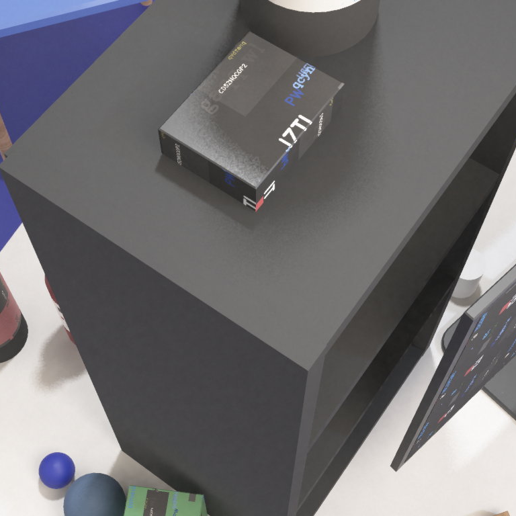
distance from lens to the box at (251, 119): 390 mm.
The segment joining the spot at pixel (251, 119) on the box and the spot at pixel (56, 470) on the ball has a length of 450 mm.
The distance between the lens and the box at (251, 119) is 390 mm.
